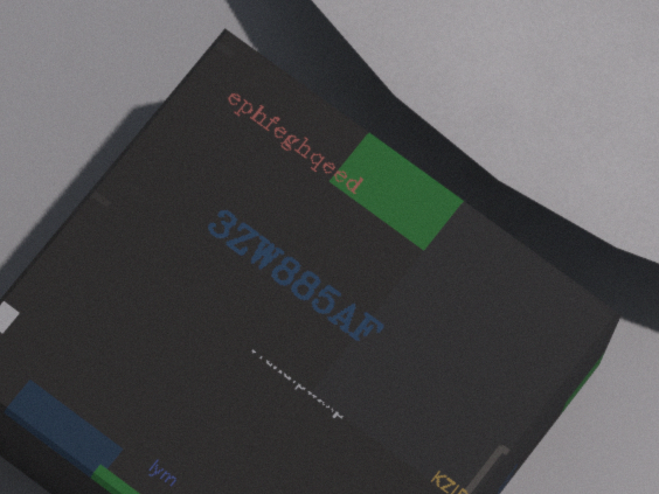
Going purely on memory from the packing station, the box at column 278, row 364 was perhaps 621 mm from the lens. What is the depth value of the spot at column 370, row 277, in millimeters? 623 mm.
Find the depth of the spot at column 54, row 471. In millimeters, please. 622 mm.
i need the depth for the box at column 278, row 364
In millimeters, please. 617 mm.
